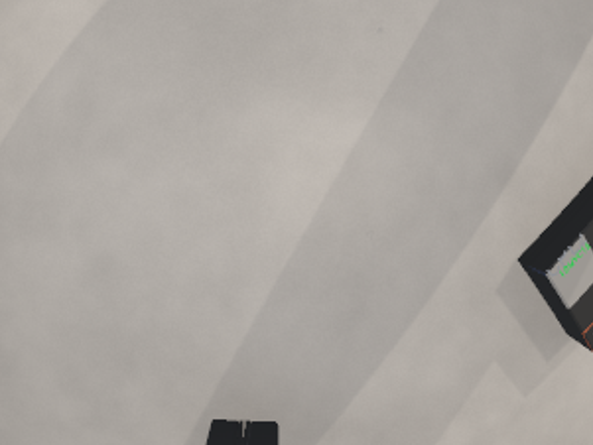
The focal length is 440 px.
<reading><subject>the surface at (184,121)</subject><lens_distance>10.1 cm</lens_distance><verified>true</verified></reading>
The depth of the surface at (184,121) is 10.1 cm.
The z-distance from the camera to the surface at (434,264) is 10.9 cm.
